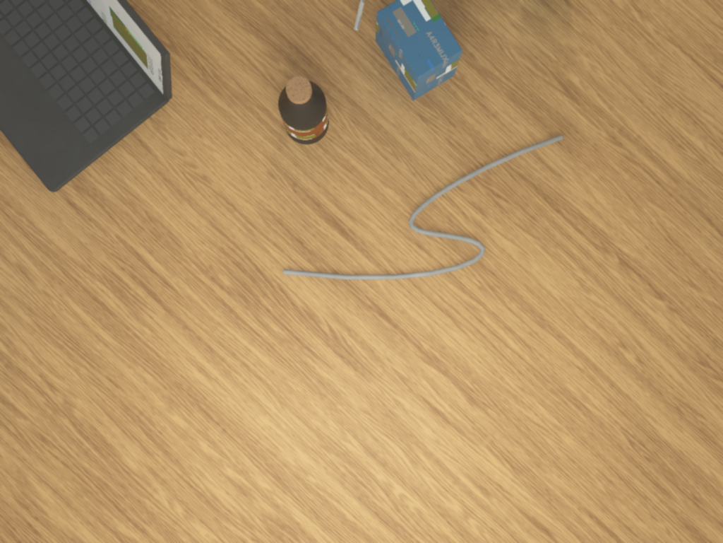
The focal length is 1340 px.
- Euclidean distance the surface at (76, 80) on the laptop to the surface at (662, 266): 0.8 m
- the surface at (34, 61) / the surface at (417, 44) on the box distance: 0.5 m
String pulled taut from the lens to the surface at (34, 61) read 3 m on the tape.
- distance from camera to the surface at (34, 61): 3 m
